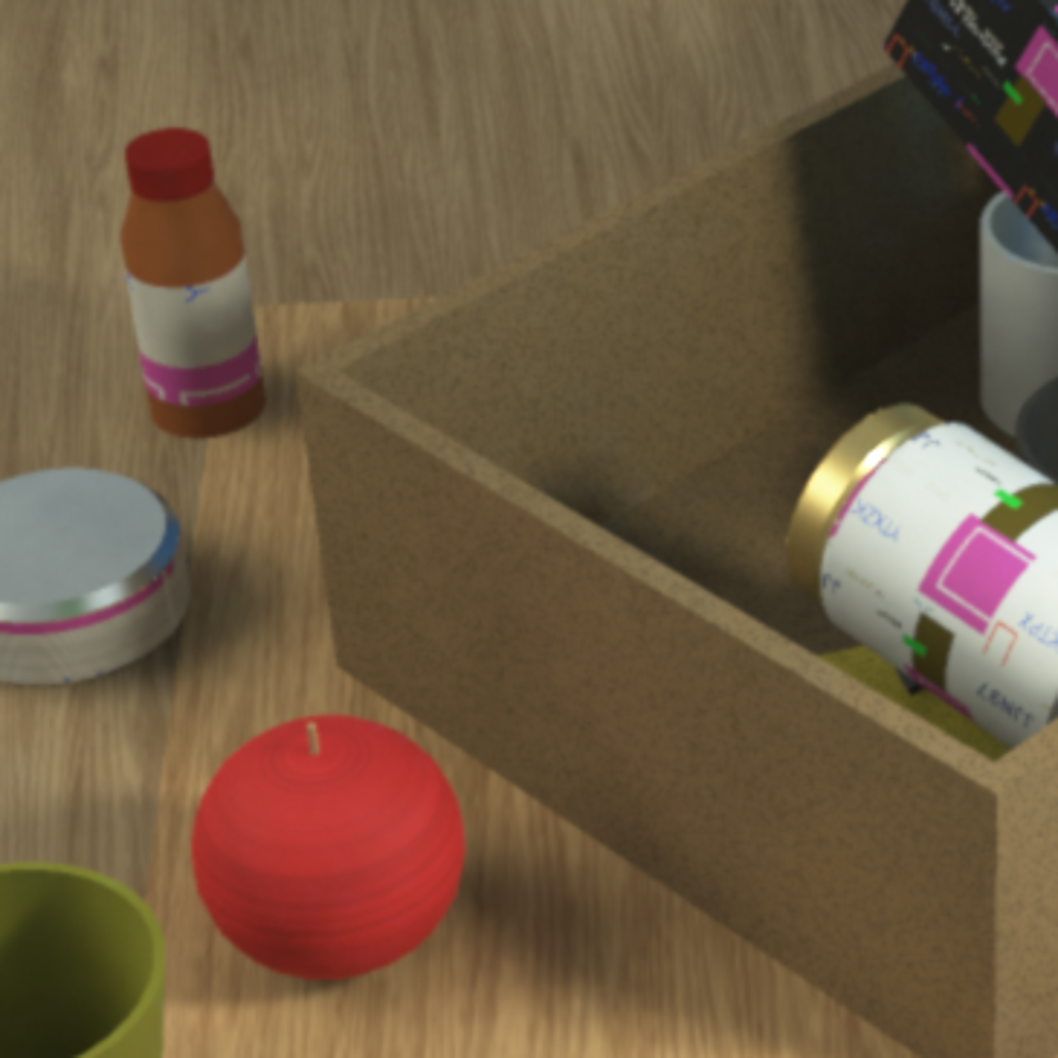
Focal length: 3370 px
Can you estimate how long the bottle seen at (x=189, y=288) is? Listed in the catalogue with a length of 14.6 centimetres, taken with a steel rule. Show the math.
Physical size ≈ 14.6 cm (from the question)
Answer: 14.6 cm
